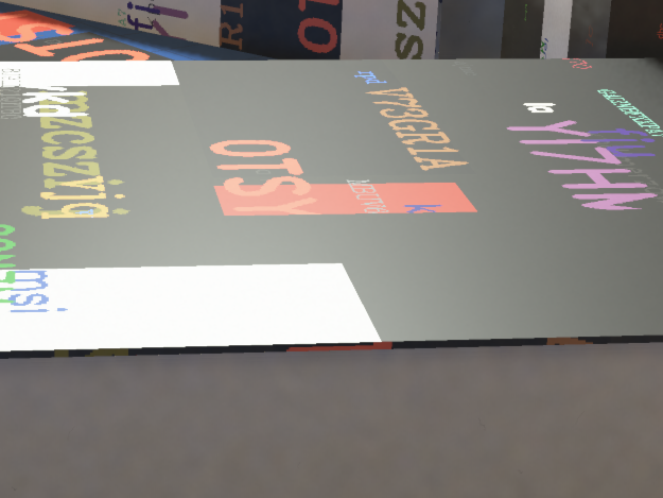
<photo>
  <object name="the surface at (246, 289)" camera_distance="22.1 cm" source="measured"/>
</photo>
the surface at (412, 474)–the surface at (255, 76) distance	12.6 cm.
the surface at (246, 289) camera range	22.1 cm.
